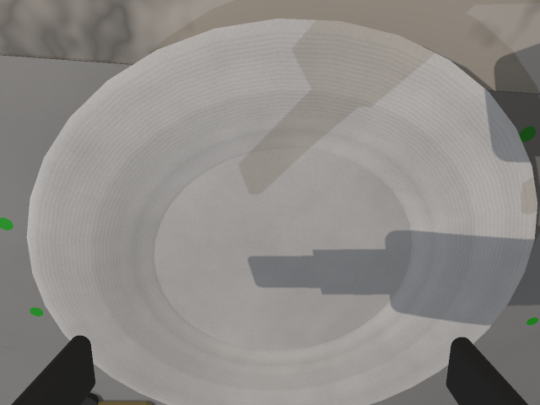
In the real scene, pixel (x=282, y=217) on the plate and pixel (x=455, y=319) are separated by 101mm, point to point.
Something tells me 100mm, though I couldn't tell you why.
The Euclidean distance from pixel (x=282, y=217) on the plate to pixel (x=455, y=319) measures 101mm.
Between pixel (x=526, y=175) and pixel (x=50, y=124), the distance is 174mm.
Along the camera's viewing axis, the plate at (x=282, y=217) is 148mm out.
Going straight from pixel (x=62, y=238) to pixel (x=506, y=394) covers 146mm.
